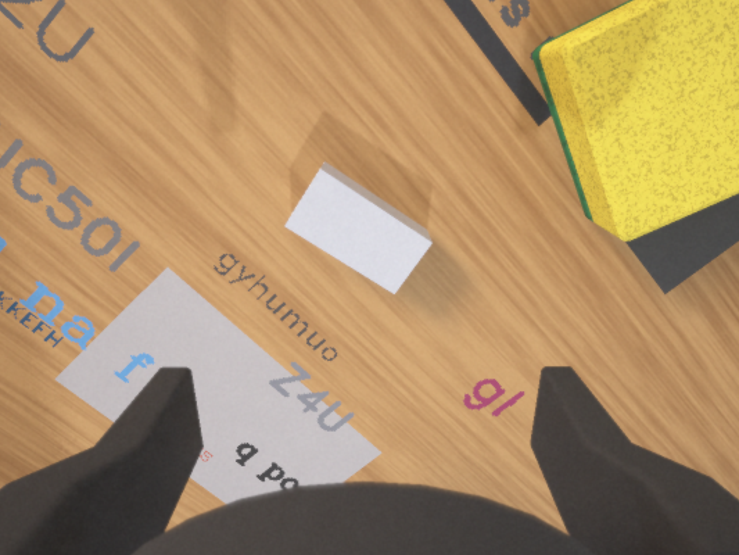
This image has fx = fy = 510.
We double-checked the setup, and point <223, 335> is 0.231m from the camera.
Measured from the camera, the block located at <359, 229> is 0.194m away.
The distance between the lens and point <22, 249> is 0.217m.
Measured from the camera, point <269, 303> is 0.225m away.
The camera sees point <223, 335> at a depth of 0.231m.
